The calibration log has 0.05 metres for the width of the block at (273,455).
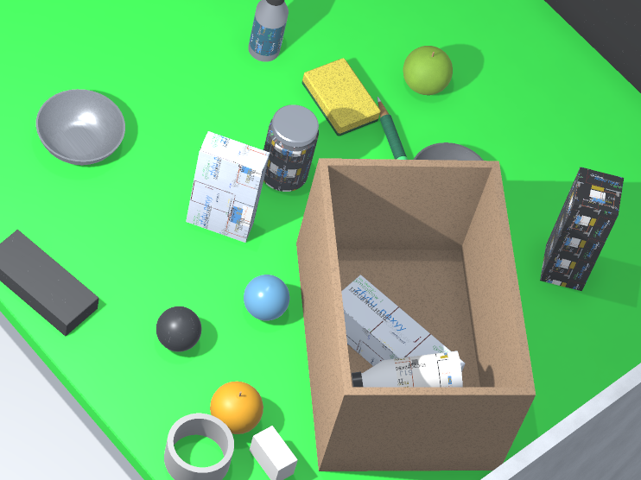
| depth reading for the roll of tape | 3.46 metres |
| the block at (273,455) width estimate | 0.05 metres |
